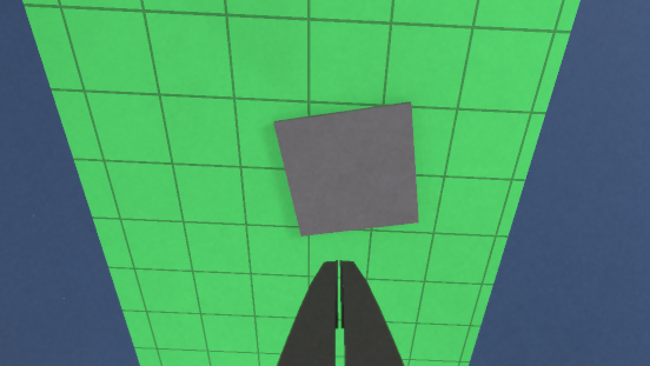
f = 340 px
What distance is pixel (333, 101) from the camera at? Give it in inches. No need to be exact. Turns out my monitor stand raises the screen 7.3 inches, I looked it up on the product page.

9 inches

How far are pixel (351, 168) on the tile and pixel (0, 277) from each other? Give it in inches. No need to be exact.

13 inches

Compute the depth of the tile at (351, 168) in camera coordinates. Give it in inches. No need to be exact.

10 inches

